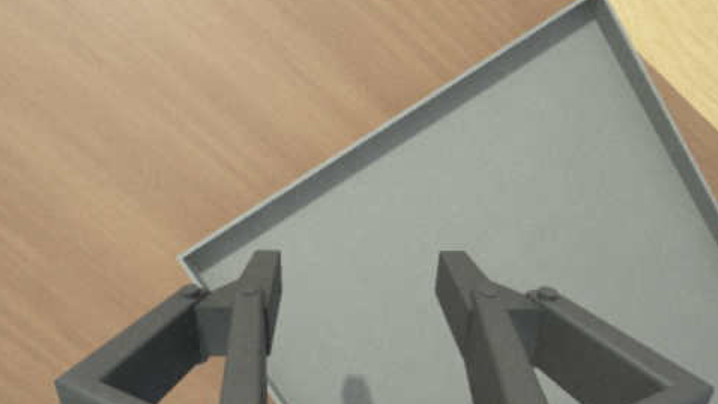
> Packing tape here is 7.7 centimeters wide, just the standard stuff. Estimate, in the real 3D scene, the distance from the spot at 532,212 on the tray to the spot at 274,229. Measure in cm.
13
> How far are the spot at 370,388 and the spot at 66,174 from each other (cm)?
17.5
